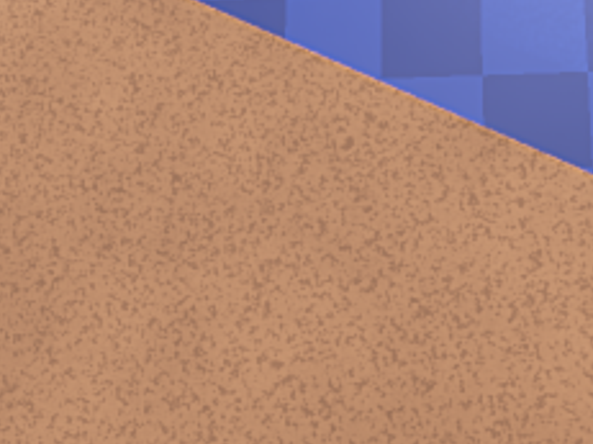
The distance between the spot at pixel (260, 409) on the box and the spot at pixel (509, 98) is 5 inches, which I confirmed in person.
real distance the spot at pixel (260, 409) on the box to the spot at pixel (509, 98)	5 inches.
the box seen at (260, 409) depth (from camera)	7 inches.
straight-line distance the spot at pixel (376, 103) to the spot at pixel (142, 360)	3 inches.
